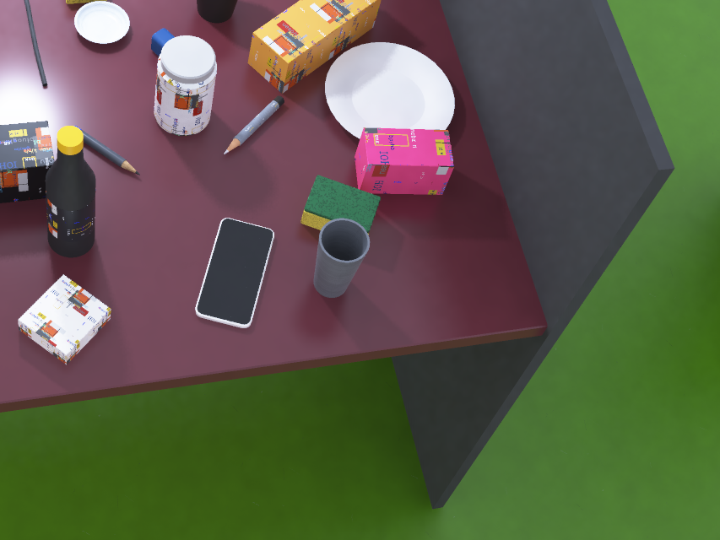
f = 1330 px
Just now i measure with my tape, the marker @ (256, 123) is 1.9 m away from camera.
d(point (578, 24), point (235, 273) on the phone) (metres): 0.6
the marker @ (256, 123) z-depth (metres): 1.9
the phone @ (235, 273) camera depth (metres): 1.8
